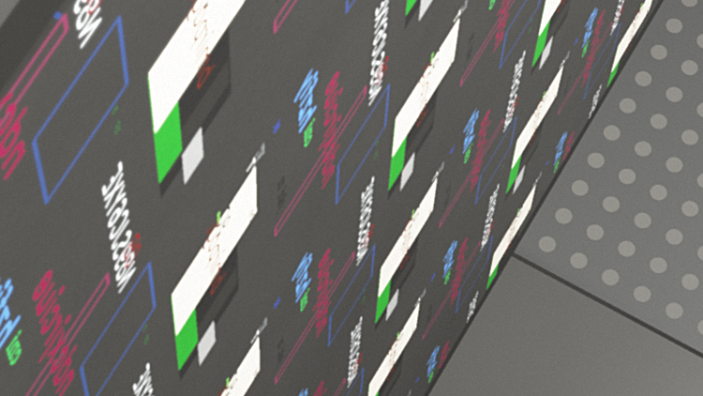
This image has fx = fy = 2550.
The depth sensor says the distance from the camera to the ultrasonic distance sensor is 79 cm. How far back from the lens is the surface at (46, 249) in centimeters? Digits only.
21.6
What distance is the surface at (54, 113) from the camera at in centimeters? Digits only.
20
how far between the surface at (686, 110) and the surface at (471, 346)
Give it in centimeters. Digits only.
9
